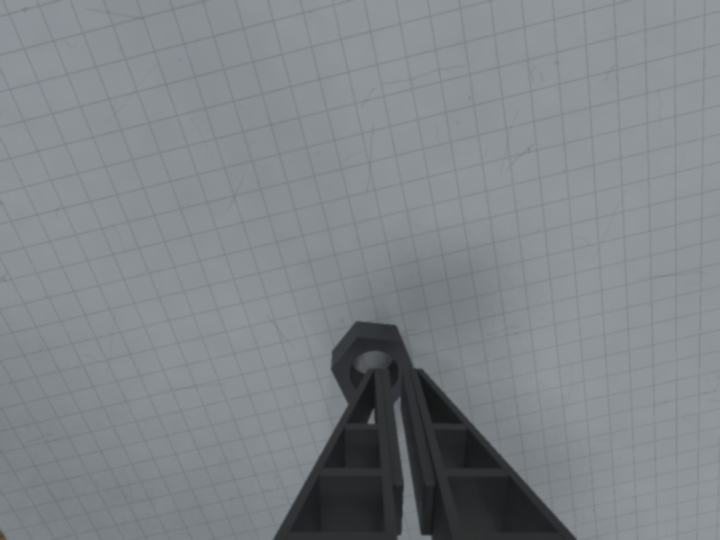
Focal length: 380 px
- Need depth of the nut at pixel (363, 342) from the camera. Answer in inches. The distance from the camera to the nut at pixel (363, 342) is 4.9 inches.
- 4.9 inches
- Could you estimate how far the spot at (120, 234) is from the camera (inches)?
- 4.9 inches
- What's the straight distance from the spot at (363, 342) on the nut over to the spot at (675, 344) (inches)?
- 4.8 inches
